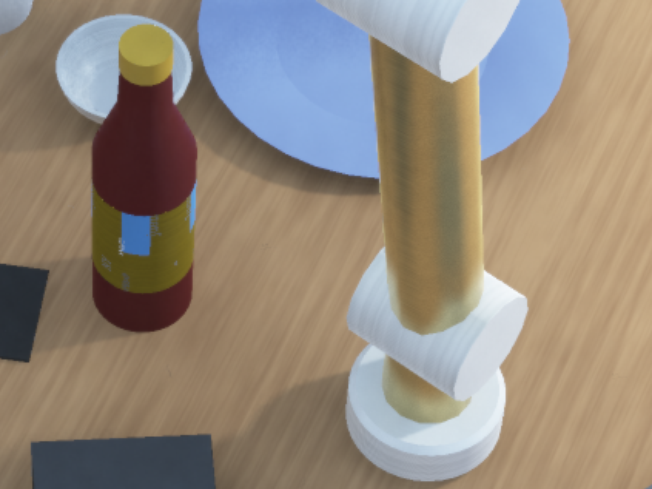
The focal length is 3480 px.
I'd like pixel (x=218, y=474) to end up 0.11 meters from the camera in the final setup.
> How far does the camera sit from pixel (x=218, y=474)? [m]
about 2.01 meters
